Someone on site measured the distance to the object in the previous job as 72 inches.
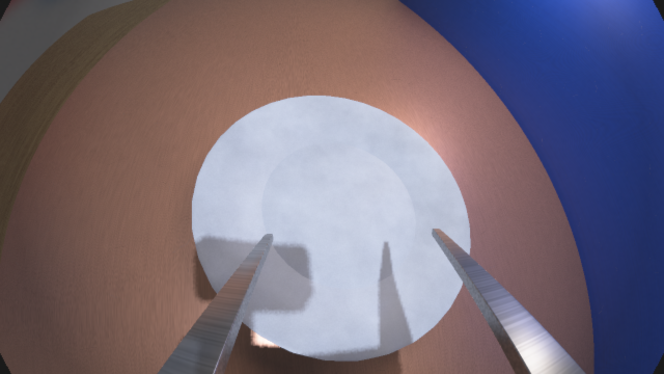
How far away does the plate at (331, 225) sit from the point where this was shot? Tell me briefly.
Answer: It's 7.1 inches away.
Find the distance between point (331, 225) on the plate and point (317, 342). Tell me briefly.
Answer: roughly 3.5 inches
